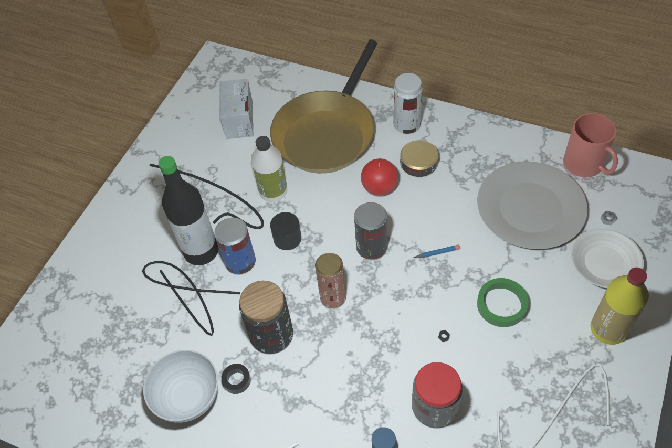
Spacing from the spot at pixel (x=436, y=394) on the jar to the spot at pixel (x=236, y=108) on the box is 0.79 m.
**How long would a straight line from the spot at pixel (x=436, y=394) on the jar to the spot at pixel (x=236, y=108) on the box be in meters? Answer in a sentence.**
I get 0.79 m.

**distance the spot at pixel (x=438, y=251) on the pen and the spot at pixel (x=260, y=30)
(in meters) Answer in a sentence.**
It comes to 1.58 m.

